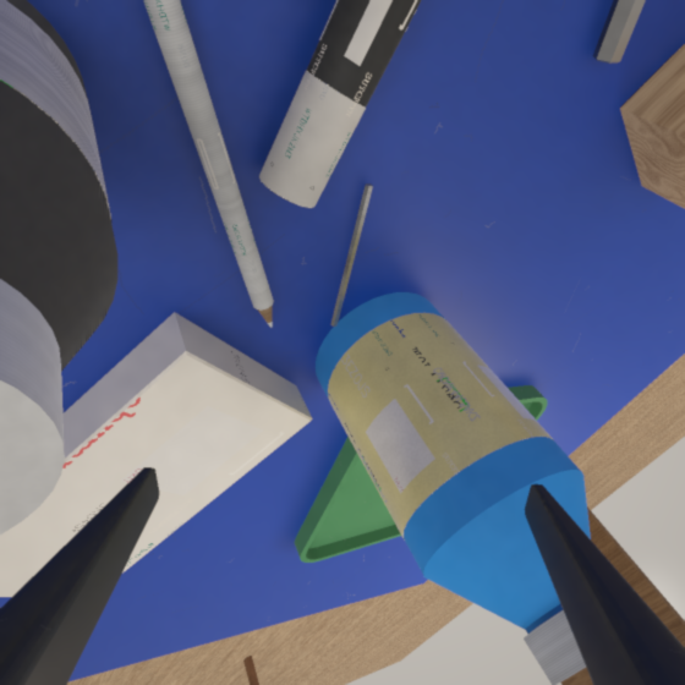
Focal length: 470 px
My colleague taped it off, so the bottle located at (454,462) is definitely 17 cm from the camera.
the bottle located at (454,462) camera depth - 17 cm
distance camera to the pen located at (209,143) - 14 cm
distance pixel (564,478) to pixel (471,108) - 14 cm
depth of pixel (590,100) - 20 cm
